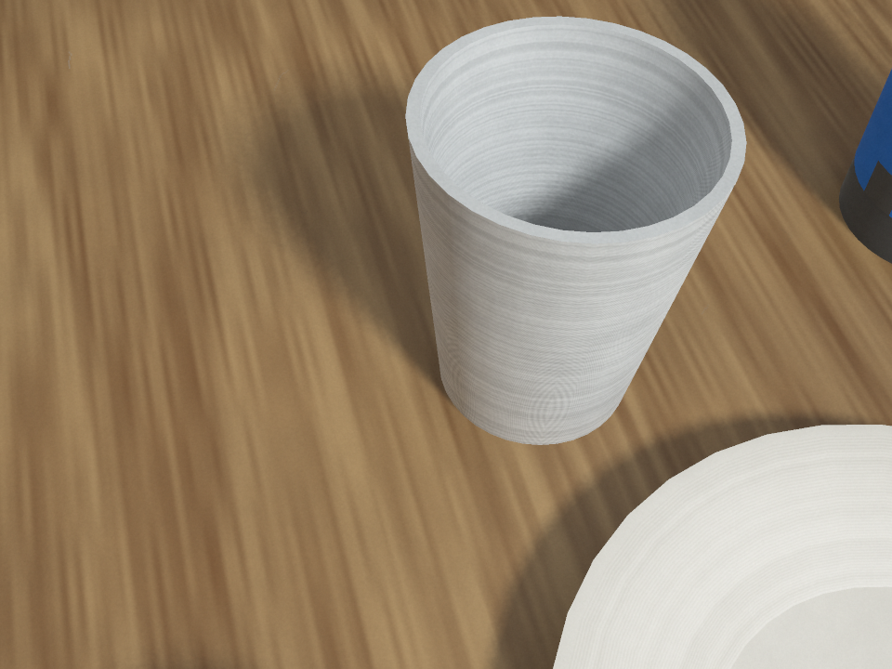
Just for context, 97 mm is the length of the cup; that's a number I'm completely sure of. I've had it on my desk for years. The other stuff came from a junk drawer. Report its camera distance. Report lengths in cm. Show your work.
Real span = 9.7 cm (your figure)
Edges: (442, 382), (629, 28)
Span in the image = sqrt((629 - 442)^2 + (382 - 28)^2) = 400 px
Focal length ≈ 1150 px
Distance = focal length * real span / span in the image = 1150 * 9.7 / 400 = 27.9 cm
